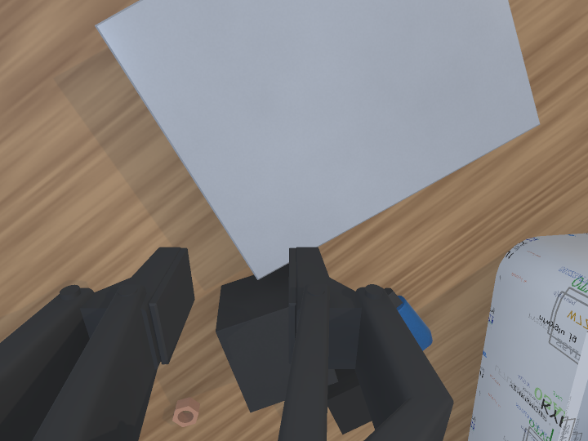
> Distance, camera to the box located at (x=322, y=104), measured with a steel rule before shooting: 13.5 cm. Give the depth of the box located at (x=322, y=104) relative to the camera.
13.5 cm.
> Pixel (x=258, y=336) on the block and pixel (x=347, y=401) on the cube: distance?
7.2 cm.
